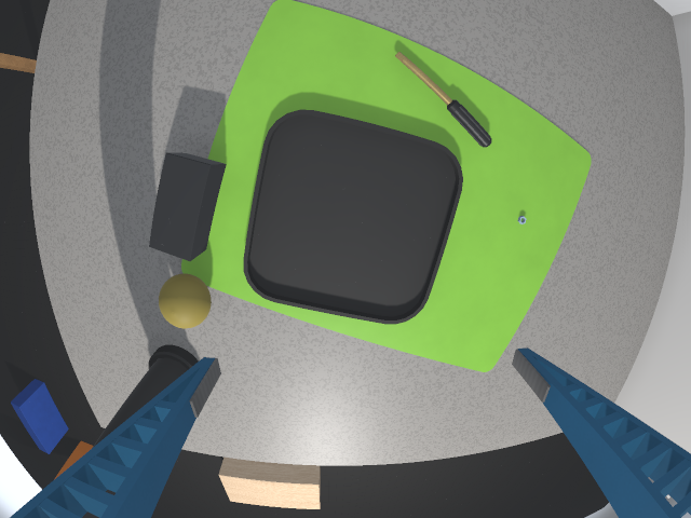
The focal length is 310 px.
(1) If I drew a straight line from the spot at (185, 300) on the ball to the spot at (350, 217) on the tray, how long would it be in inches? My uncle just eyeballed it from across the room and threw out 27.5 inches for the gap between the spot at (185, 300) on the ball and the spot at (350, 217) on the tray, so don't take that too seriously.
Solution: I'd say 8.2 inches.
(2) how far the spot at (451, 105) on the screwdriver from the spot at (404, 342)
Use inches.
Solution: Approximately 12 inches.
